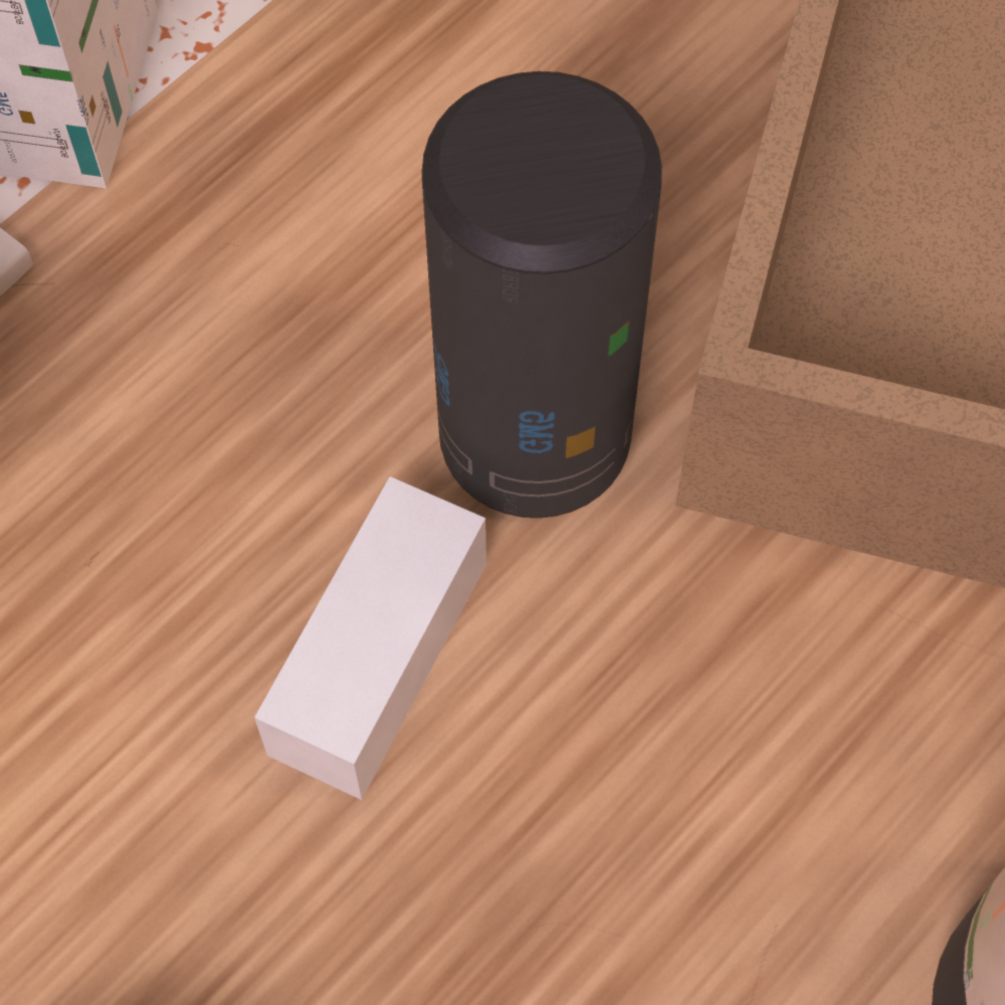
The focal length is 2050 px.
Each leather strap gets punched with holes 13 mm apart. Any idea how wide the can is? 51 mm.
